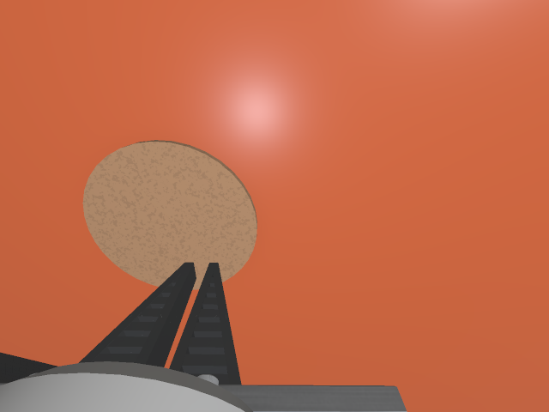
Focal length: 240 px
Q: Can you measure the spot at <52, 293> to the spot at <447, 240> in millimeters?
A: Approximately 267 millimeters.
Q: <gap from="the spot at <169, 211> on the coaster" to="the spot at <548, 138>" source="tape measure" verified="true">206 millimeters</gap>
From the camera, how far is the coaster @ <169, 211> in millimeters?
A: Approximately 136 millimeters.
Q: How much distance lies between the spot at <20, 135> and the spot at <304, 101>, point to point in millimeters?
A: Approximately 144 millimeters.
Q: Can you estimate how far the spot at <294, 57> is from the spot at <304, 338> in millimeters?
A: Approximately 191 millimeters.
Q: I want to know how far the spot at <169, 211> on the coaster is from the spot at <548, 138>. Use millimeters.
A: 206 millimeters.
